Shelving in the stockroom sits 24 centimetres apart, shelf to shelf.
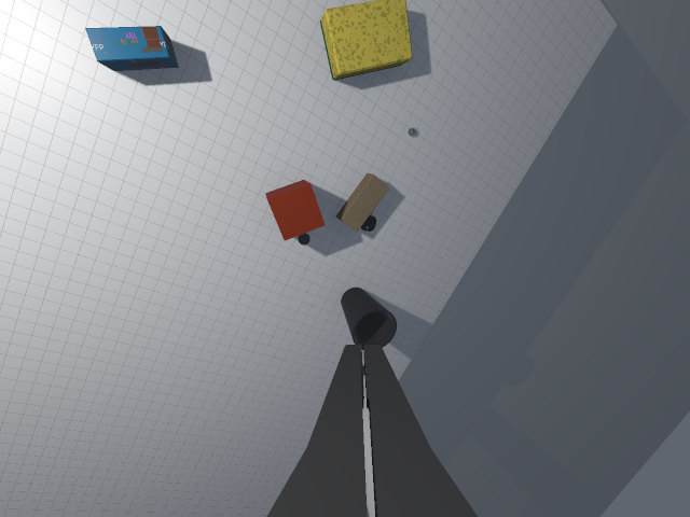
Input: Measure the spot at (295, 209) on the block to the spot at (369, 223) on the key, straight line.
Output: Approximately 13.4 centimetres.
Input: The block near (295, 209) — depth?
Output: Approximately 36.3 centimetres.
